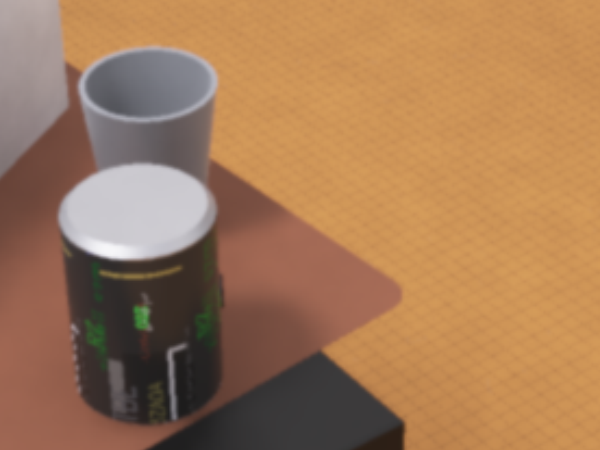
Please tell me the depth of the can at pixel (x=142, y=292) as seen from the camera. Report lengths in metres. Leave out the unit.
0.869
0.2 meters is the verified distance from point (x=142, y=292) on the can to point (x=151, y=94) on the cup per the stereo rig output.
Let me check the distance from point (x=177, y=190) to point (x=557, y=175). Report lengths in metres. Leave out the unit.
1.298
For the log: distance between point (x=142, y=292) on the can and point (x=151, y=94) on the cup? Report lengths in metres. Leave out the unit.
0.2
